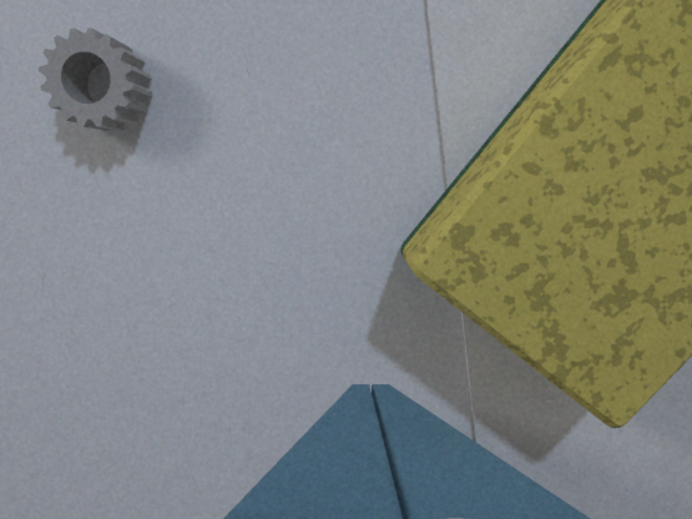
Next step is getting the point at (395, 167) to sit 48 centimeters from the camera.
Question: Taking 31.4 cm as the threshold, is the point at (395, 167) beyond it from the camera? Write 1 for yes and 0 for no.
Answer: 0

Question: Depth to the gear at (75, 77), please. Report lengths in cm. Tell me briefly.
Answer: The camera sees the gear at (75, 77) at a depth of 14.3 cm.

